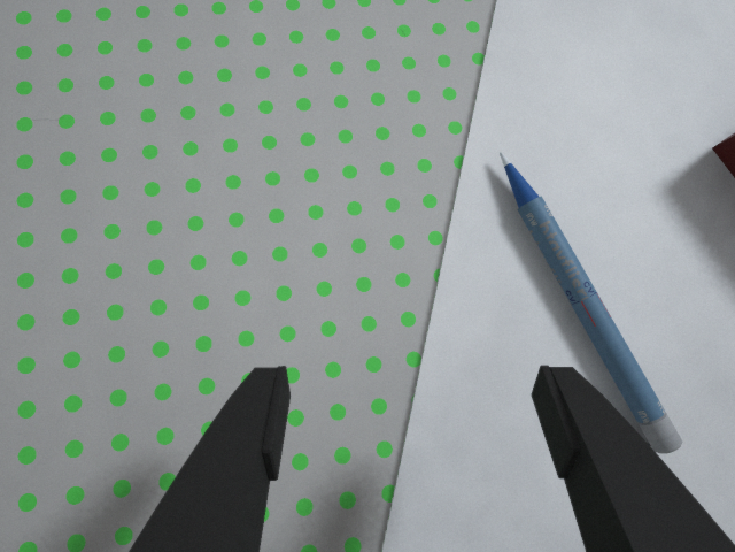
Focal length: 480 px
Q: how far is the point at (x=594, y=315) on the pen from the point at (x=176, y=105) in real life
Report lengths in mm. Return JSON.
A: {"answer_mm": 189}
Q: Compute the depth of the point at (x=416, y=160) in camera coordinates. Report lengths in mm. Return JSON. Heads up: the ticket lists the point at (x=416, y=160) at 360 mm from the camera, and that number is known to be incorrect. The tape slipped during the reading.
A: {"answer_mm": 204}
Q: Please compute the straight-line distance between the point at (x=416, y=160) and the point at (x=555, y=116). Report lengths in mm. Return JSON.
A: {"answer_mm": 65}
